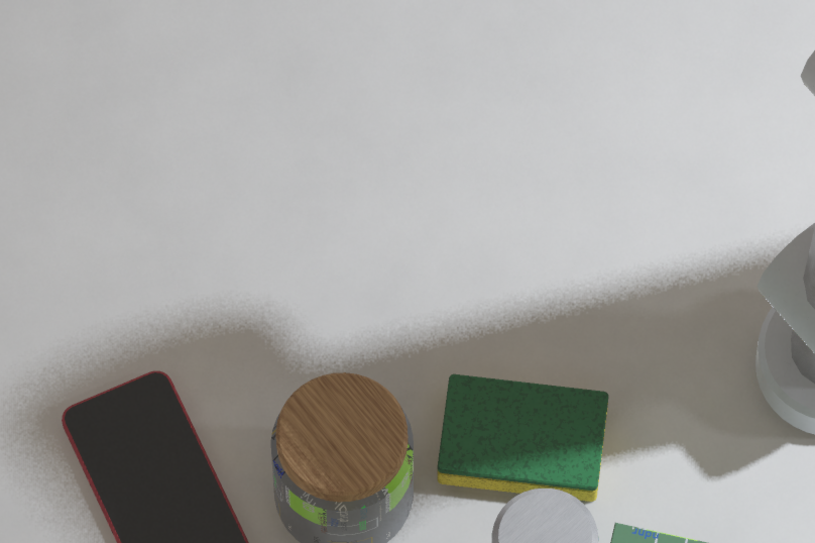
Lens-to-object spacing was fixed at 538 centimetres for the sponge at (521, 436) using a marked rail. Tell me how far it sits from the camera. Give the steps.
Depth ≈ 538.0 cm (given)
No estimate is needed, so the answer is 538.0 cm.
